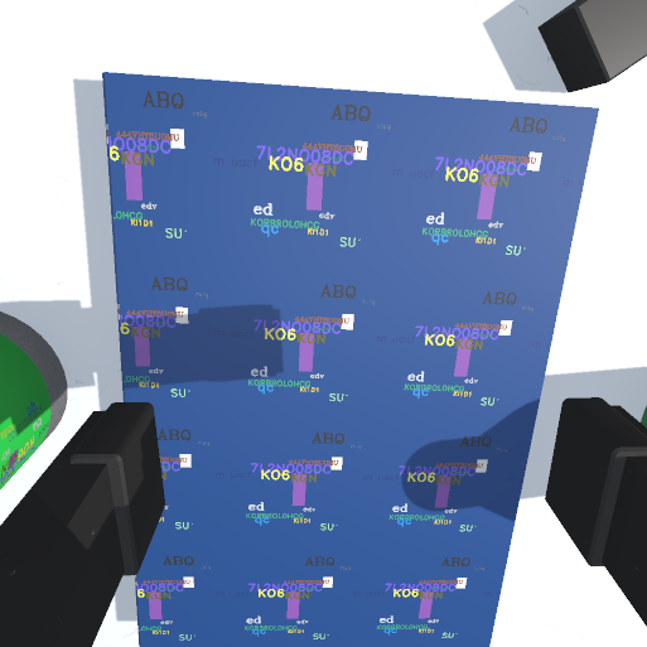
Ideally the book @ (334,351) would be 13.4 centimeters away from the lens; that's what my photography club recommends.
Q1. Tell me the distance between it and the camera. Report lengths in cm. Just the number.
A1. 18.5

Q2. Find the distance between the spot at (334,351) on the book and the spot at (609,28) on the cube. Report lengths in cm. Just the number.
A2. 13.5

